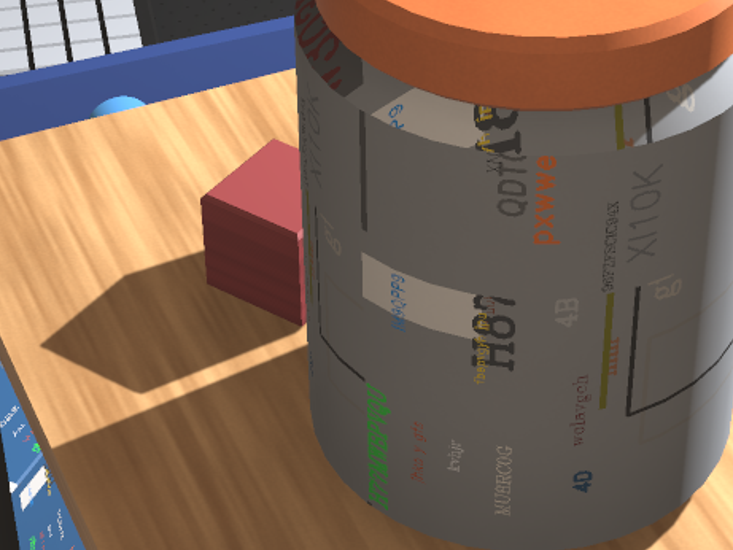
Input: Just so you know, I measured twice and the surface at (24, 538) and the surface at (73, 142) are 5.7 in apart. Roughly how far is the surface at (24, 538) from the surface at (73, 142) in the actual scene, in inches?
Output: 5.7 in.
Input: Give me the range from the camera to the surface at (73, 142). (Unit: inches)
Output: 16 in.
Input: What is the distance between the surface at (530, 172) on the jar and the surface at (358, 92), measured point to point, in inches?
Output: 1 in.
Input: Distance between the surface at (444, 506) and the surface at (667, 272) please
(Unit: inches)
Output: 2 in.
